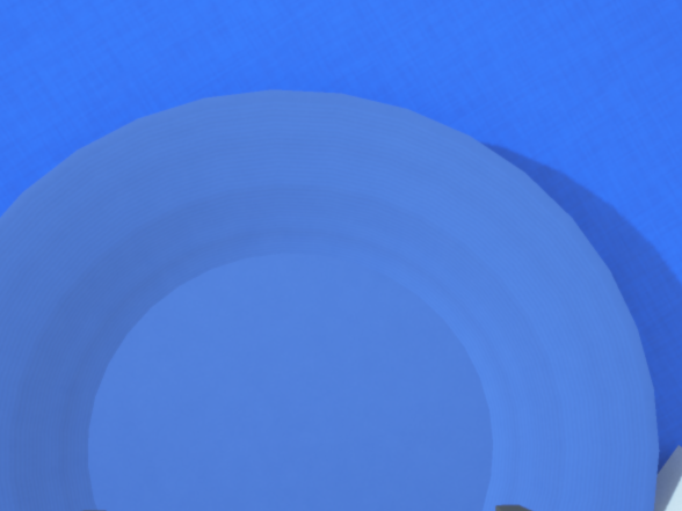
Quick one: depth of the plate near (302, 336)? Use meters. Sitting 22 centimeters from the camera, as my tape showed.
The answer is 0.22 metres.
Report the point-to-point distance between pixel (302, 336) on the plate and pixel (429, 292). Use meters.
I get 0.042 metres.
